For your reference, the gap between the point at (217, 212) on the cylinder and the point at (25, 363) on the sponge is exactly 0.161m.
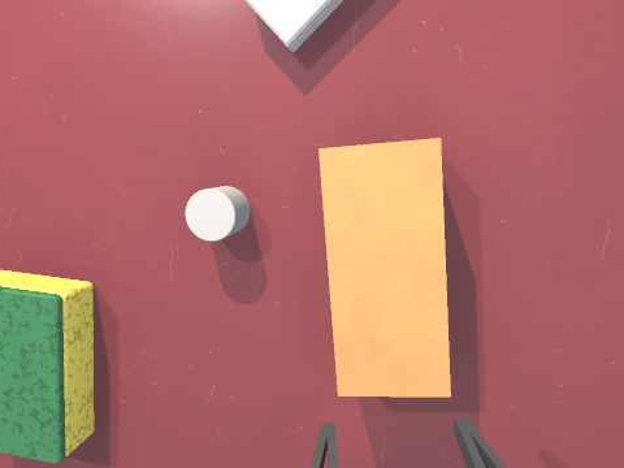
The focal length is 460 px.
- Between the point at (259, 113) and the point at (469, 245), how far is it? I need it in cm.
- 14.7 centimetres
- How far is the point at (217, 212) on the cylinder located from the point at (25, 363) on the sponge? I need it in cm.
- 16.1 centimetres
